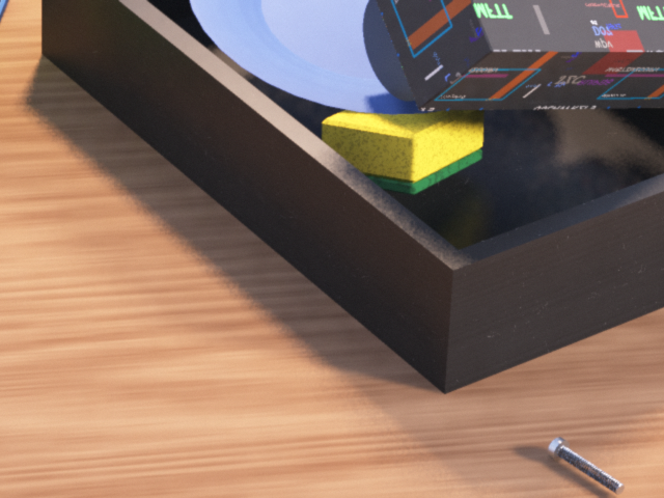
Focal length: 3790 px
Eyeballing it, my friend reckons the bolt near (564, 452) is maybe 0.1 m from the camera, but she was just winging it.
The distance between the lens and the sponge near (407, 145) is 2 m.
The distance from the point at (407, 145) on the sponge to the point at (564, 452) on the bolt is 0.2 m.
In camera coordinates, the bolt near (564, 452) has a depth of 1.8 m.
